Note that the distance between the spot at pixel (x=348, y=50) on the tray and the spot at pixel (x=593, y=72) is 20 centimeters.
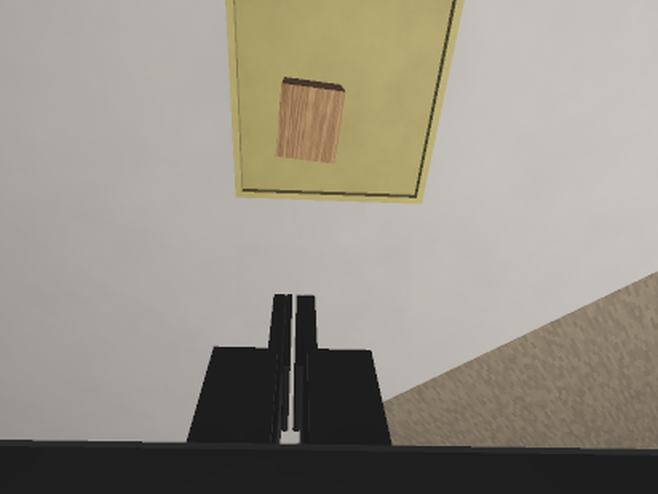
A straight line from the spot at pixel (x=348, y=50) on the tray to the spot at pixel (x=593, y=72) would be 20 centimeters long.
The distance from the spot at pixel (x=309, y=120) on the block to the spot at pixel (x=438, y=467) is 25.4 centimeters.
